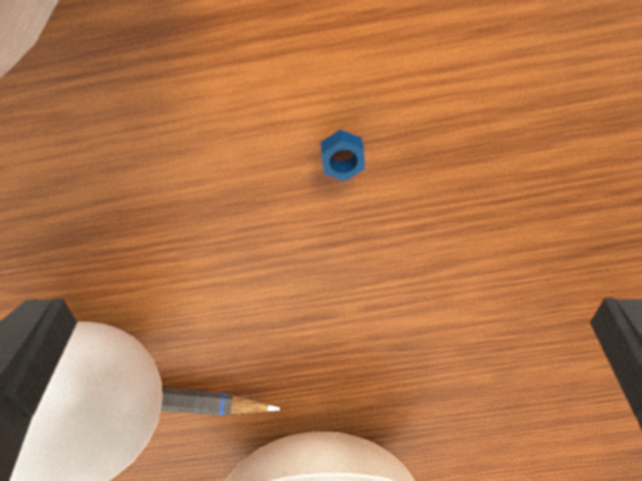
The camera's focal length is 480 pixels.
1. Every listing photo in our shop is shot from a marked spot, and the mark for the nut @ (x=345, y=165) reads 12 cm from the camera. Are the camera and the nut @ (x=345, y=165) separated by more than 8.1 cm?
Yes.
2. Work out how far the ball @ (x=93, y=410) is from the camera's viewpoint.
12.8 cm.
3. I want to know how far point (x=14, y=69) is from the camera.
10.2 cm.
